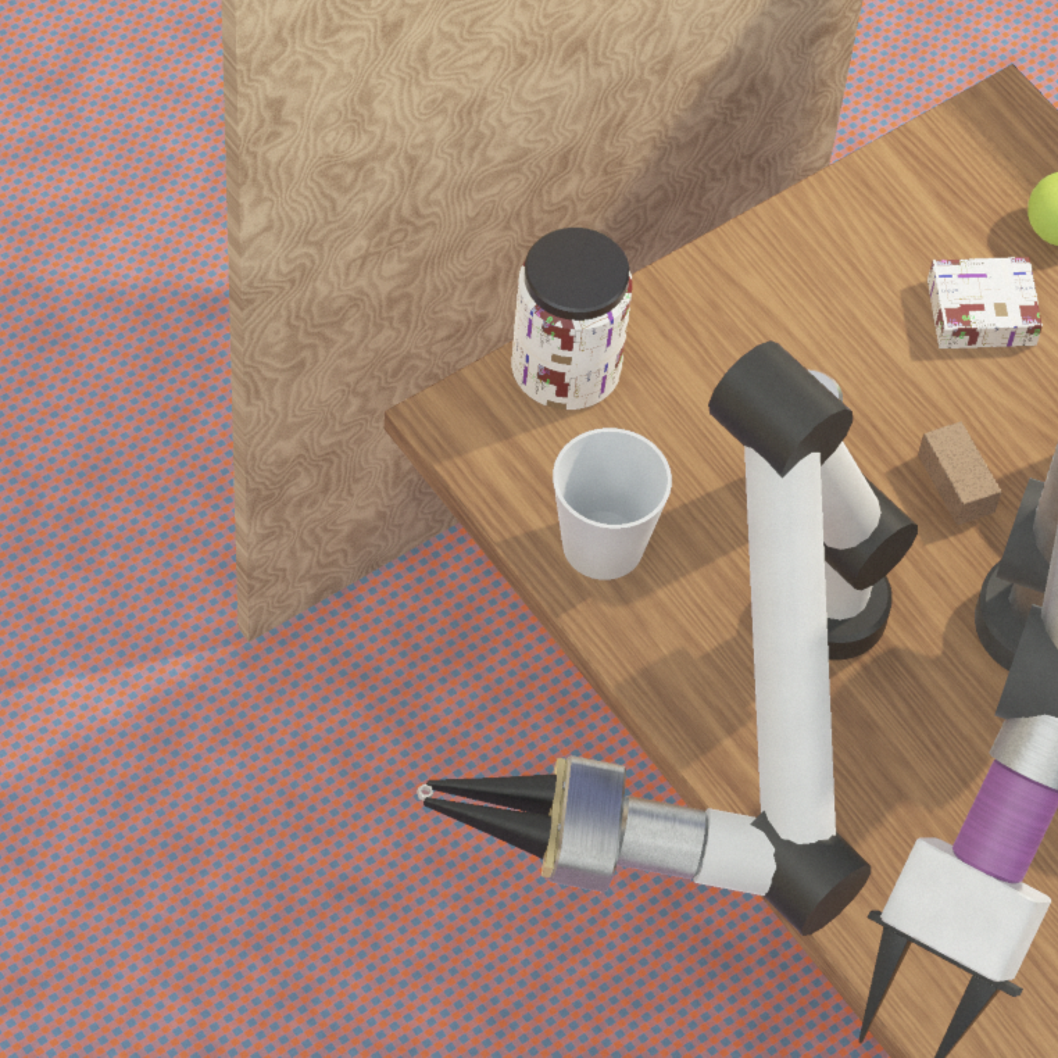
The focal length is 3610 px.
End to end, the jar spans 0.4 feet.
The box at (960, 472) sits 7.5 feet from the camera.
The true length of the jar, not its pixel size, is 0.4 feet.
